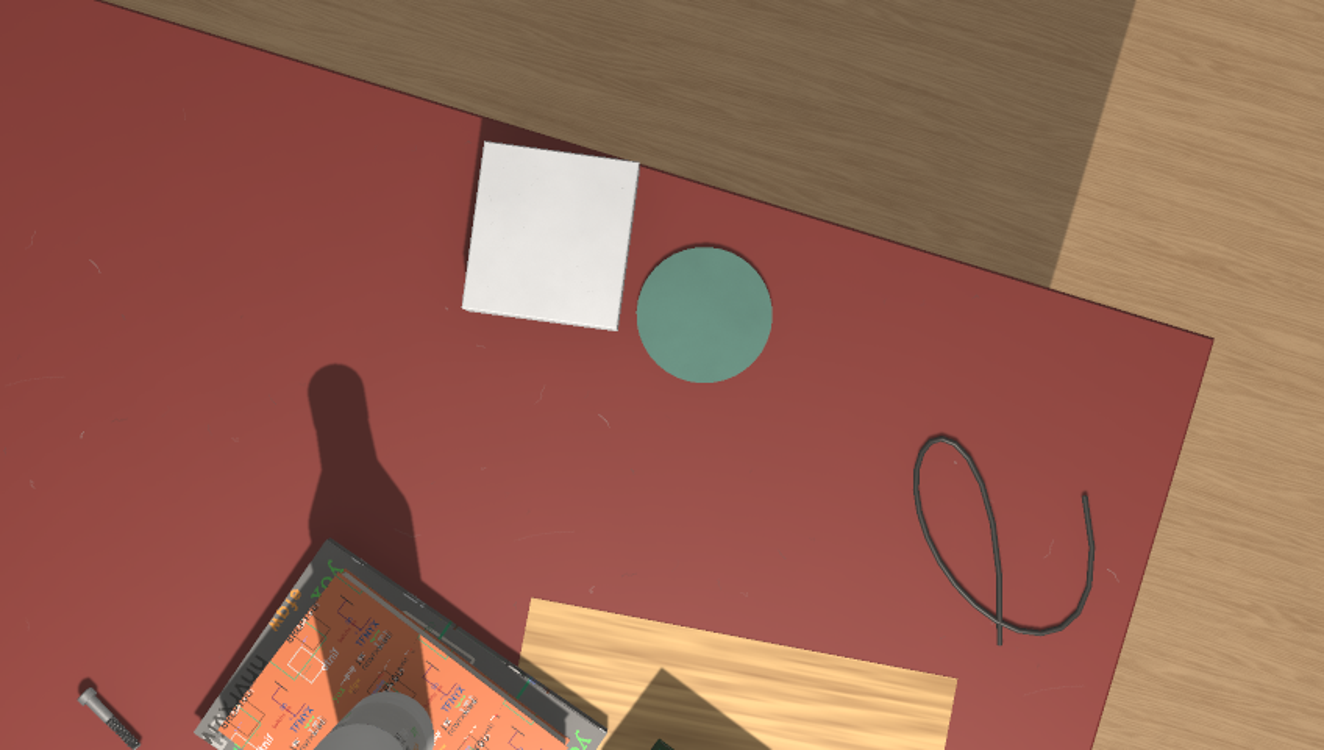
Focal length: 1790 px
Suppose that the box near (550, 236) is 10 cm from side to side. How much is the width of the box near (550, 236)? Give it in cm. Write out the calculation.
True span = 10.0 cm (your figure)
No estimate is needed, so the answer is 10.0 cm.
